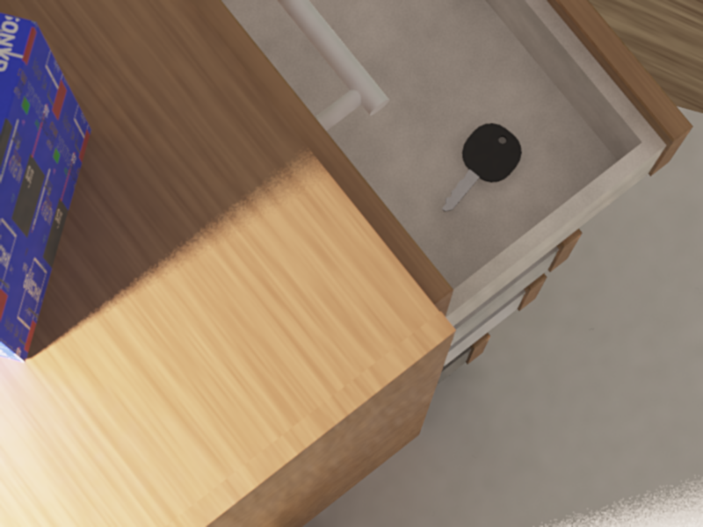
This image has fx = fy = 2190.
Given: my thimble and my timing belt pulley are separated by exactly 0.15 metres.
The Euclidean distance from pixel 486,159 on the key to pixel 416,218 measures 0.05 metres.
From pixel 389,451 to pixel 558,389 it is 0.13 metres.
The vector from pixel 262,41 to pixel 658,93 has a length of 0.21 metres.
